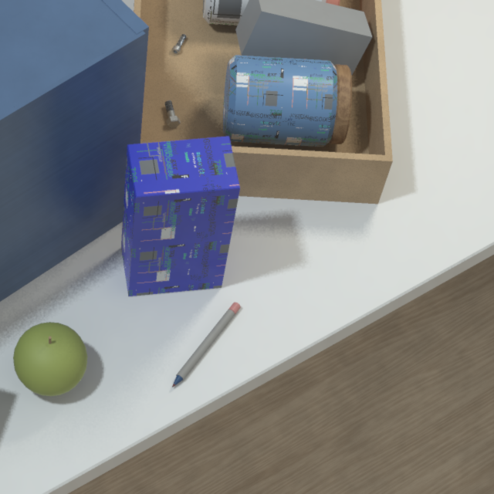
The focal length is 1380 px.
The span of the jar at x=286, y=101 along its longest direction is 0.13 metres.
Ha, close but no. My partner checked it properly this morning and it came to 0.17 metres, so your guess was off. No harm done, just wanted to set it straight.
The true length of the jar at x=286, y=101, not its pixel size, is 0.17 metres.
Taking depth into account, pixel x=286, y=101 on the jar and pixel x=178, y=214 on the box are 0.29 metres apart.
